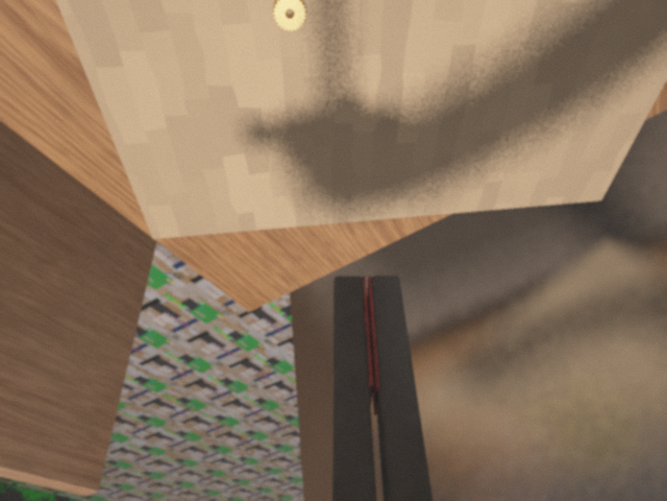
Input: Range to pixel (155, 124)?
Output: 12.9 inches.
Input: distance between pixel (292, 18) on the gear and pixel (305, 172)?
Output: 5 inches.
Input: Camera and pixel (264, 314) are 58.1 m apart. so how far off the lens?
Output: About 58.1 inches, going by the photo. Is 58.1 m a typo?
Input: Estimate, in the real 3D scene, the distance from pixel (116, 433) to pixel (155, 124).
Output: 80 inches.
